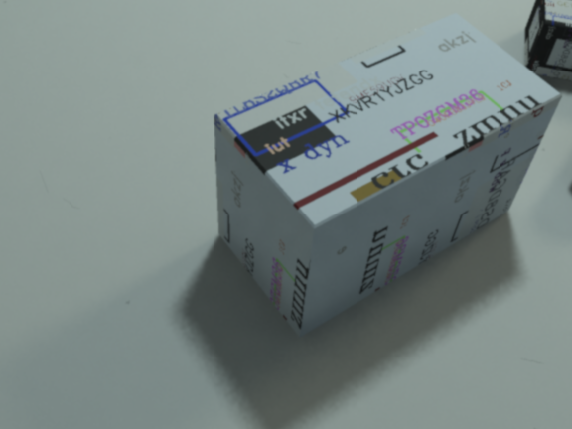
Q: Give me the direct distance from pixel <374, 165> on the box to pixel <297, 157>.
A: 29 millimetres
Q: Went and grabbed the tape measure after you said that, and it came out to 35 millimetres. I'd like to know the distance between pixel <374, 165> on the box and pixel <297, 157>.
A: 35 millimetres
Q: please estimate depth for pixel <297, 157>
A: 321 millimetres
